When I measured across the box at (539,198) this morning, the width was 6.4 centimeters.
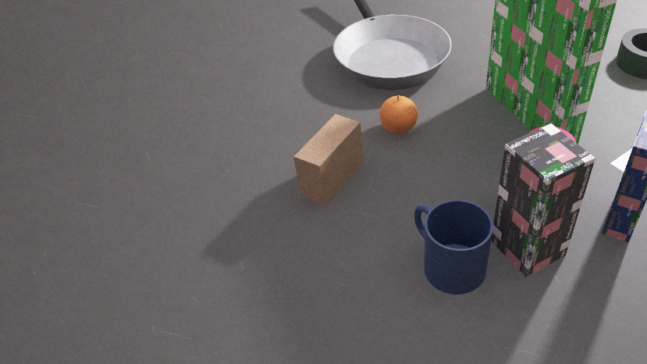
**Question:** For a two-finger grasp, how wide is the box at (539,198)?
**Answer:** 6.4 centimeters

